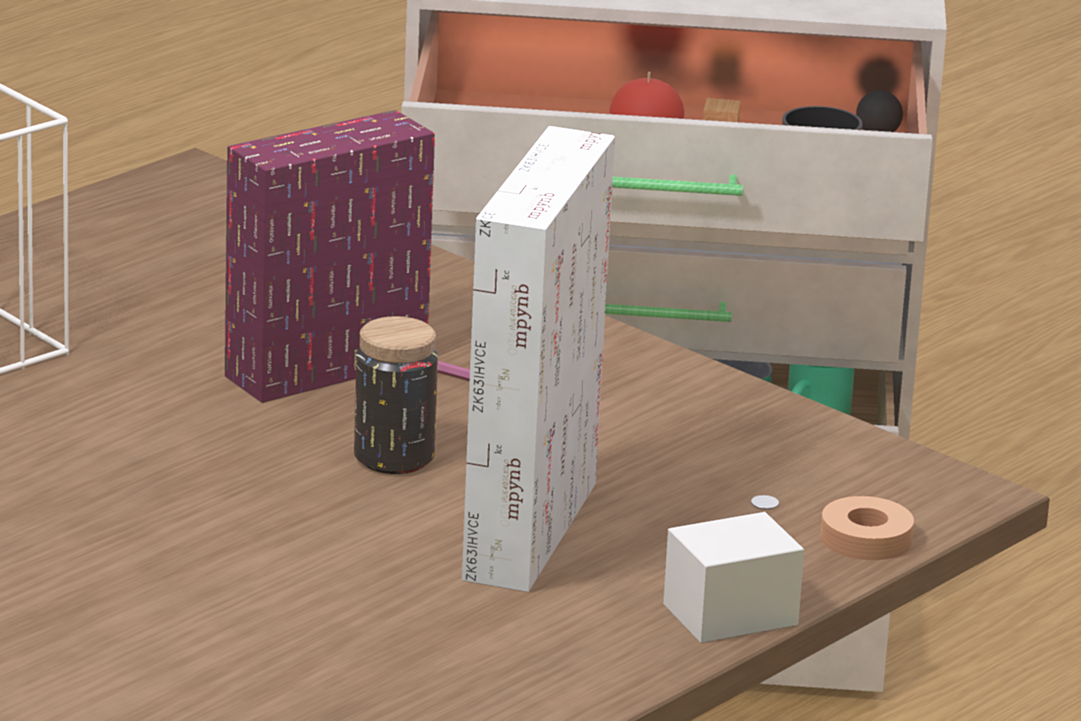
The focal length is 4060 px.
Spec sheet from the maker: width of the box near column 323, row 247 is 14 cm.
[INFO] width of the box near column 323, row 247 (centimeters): 14
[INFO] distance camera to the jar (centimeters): 256
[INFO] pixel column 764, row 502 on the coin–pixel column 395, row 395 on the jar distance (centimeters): 24
